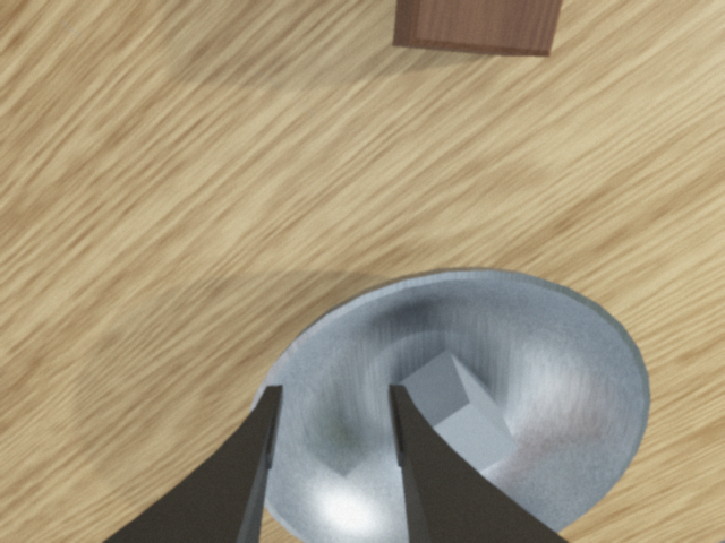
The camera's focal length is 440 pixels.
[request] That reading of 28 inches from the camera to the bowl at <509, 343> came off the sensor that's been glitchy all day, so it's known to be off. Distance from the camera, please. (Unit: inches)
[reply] 8.4 inches
